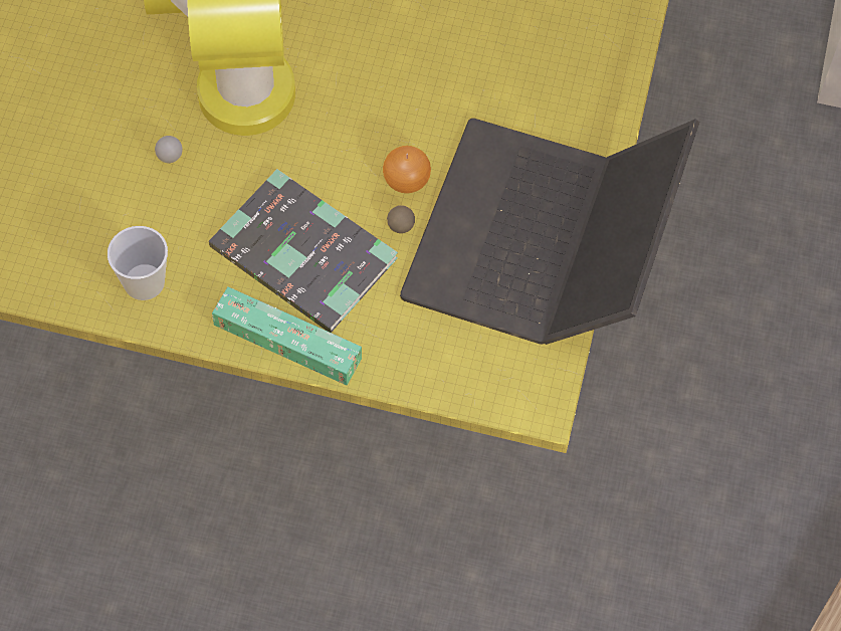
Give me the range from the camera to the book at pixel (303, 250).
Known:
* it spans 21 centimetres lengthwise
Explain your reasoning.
True size = 21.0 cm (given)
Opposite edges: (242, 205), (365, 294)
Apparent size = sqrt((365 - 242)^2 + (294 - 205)^2) = 152 px
Focal length ≈ 1960 px
Depth = focal length * true size / apparent size = 1960 * 21.0 / 152 = 270.8 cm
